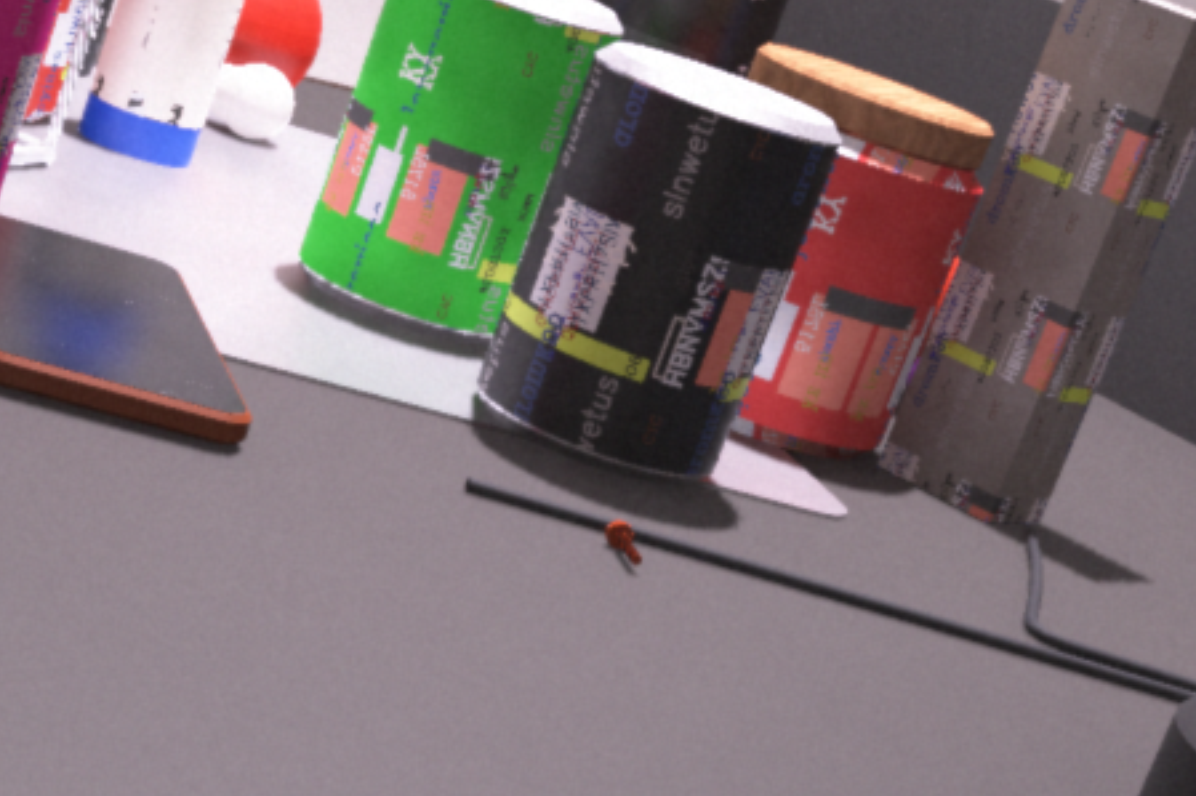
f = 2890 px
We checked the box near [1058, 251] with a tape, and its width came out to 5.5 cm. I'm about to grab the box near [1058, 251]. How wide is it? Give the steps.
Real size = 5.5 cm (your figure)
So the width is 5.5 cm.
